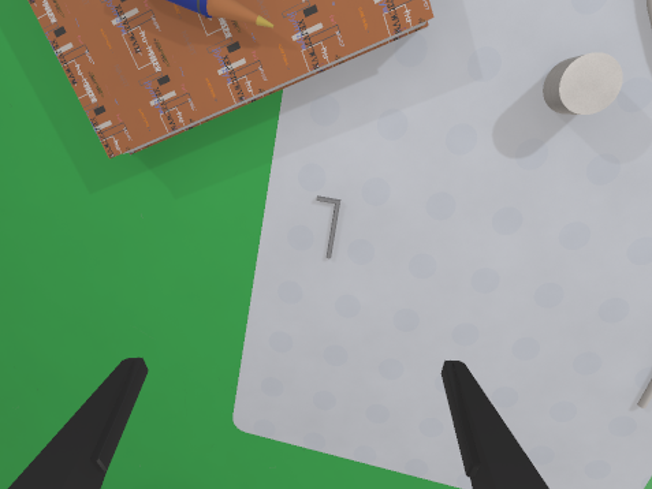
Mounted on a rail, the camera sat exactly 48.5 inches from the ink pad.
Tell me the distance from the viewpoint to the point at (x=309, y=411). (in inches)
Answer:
Around 14.8 inches
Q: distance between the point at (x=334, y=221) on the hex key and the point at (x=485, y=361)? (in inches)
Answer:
Around 6.7 inches
